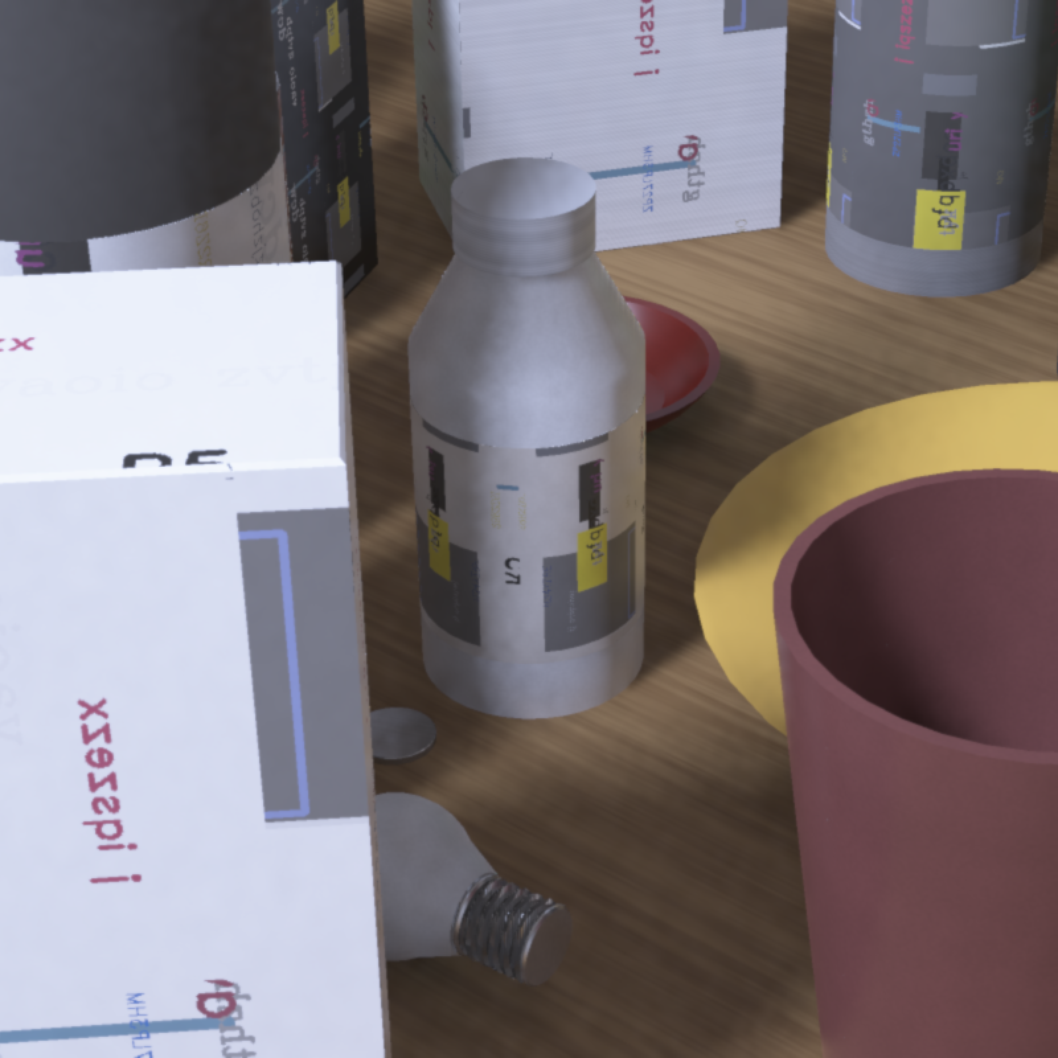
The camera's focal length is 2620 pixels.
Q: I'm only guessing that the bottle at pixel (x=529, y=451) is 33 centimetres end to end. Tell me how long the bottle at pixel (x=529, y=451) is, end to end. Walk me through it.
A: Distance ≈ 56.6 cm
Edges: (526, 158), (526, 717)
Apparent size = 717 - 158 = 559 px
Physical size = distance × apparent size / focal length = 56.6 × 559 / 2620 = 12.1 cm
